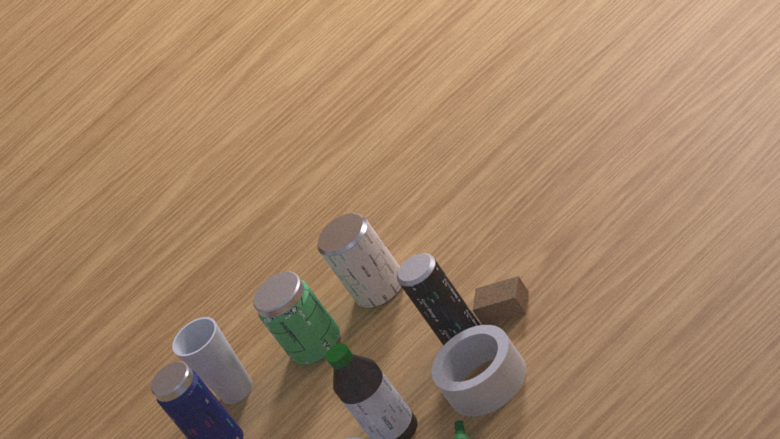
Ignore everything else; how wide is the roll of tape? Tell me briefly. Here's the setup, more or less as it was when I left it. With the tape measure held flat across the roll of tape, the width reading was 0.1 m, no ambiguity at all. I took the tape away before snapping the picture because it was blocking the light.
0.1 m wide.

